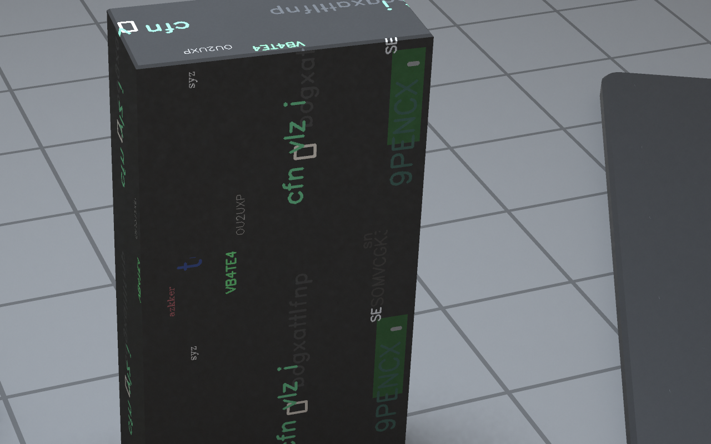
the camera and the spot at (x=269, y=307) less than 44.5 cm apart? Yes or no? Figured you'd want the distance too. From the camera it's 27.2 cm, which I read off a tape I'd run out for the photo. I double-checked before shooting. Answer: yes
